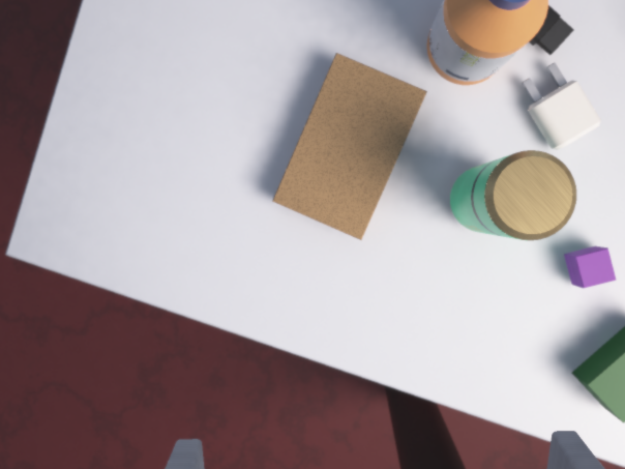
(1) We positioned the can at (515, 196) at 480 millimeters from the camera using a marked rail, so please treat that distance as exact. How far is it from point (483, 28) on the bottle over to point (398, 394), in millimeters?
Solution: approximately 1178 millimeters
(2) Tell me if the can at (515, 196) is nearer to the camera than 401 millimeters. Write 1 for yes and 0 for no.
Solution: 0
